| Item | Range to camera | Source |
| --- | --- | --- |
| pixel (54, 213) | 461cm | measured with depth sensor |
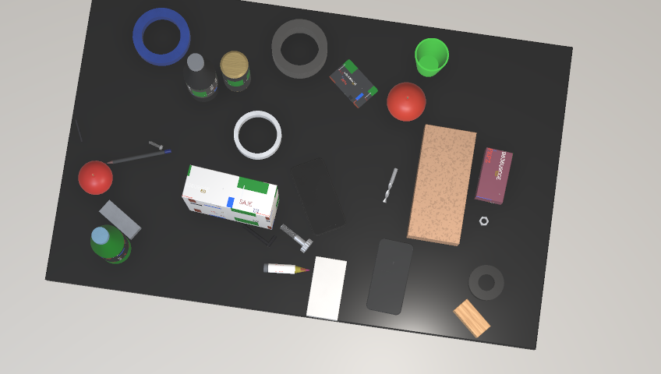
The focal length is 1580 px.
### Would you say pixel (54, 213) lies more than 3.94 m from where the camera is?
yes

